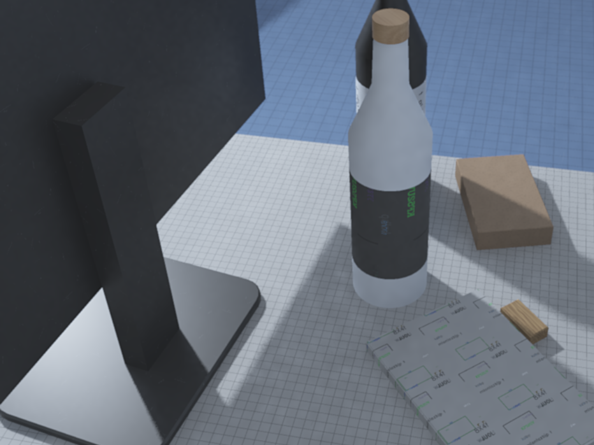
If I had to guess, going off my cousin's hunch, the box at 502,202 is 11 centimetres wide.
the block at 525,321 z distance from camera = 79.7 centimetres
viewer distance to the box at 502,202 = 91.9 centimetres
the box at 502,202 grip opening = 8.8 centimetres
